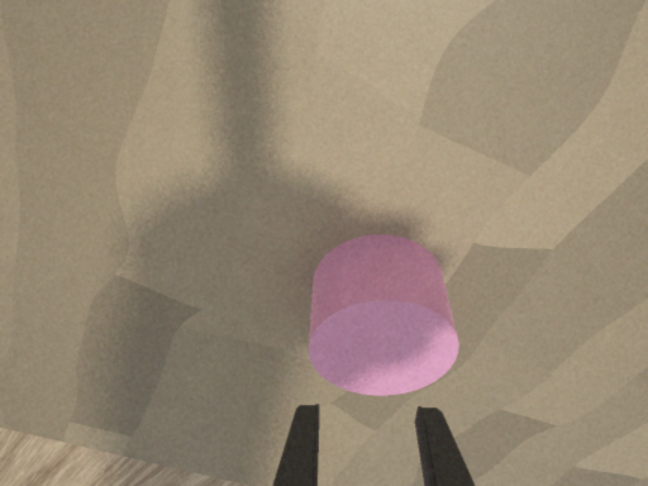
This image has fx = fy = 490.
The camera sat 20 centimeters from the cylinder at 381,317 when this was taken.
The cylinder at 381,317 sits 20 centimeters from the camera.
